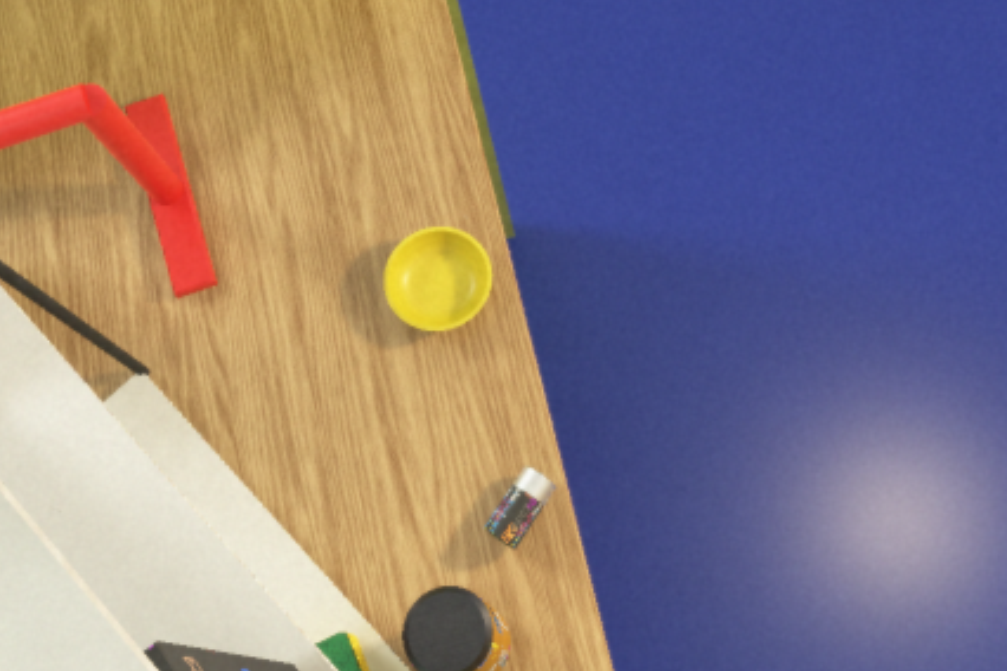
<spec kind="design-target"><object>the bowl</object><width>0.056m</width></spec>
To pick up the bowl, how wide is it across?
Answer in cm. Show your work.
Distance ~ 103.2 cm
Edge pixels: (384, 278), (490, 278)
Apparent size = 490 - 384 = 106 px
Focal length ~ 1430 px
True size = distance * apparent size / focal length = 103.2 * 106 / 1430 = 7.6 cm
